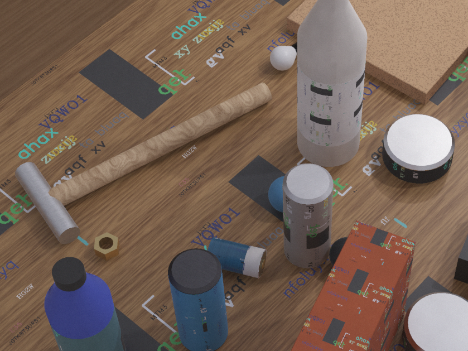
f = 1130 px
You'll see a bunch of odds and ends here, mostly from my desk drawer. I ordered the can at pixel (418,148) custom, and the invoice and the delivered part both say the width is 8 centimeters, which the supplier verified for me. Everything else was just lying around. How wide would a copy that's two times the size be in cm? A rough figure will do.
16 centimeters
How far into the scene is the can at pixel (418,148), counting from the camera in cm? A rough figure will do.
129 centimeters
